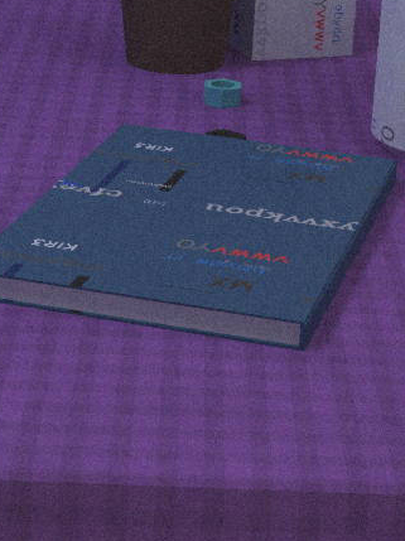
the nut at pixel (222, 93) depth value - 0.88 m
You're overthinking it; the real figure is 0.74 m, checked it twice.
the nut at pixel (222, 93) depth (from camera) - 0.74 m
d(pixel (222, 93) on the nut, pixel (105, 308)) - 0.23 m
